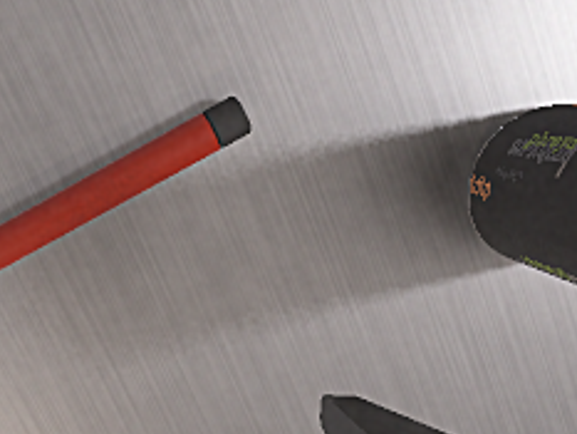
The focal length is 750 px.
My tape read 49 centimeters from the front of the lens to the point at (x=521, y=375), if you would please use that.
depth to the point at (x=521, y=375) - 49 centimeters.
